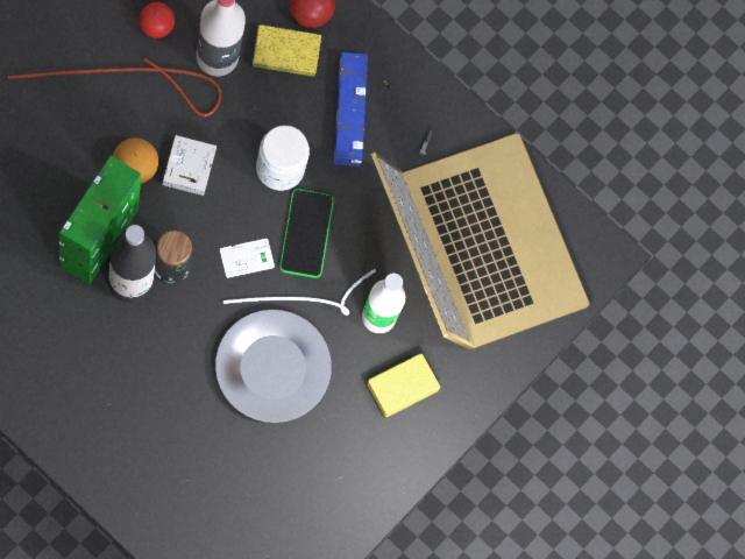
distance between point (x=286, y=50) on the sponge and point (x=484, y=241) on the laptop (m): 0.49
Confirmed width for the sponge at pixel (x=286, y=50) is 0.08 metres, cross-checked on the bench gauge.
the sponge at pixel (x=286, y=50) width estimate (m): 0.08
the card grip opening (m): 0.05
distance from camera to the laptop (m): 5.18
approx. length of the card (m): 0.09
